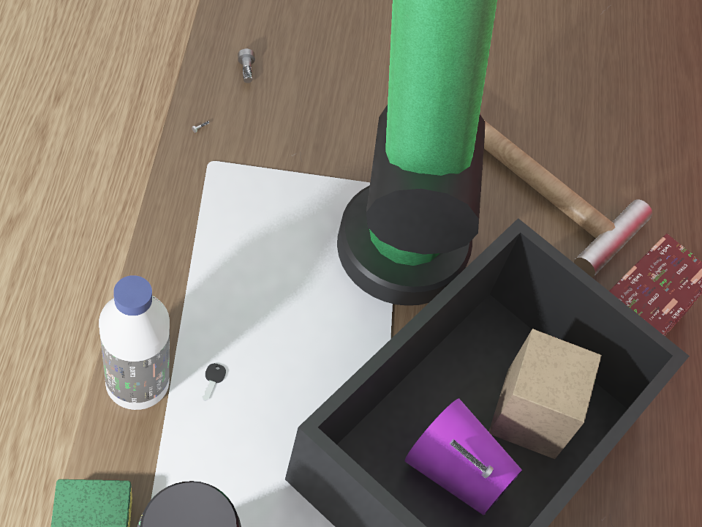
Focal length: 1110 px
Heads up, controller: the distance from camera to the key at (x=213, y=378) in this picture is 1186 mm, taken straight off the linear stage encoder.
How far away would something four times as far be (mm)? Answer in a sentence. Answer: It works out to 4744 mm.
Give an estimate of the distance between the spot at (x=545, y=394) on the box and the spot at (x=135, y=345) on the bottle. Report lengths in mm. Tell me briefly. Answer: Straight line: 409 mm.
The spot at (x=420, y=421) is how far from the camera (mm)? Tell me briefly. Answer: 1192 mm.
